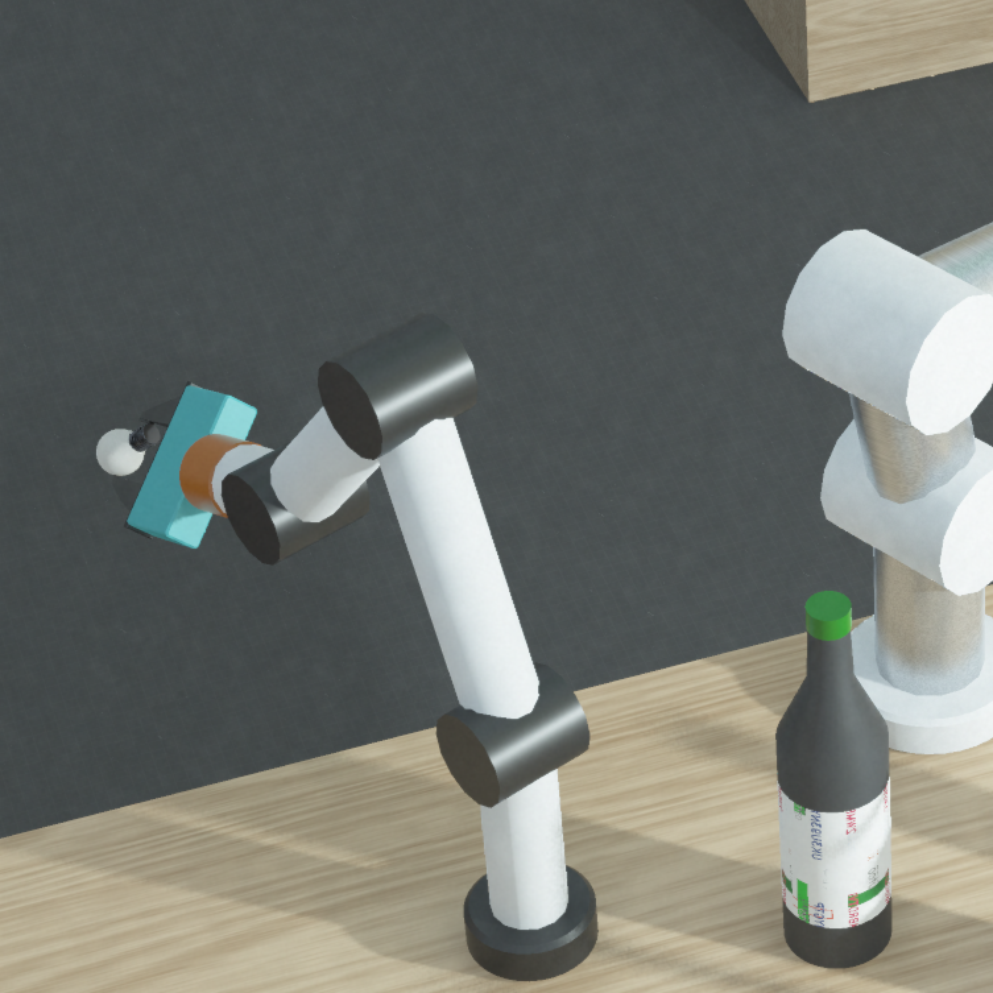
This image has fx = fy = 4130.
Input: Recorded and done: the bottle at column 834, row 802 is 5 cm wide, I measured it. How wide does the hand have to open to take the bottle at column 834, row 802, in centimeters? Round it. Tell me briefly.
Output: 5 cm, going by the figure you gave.
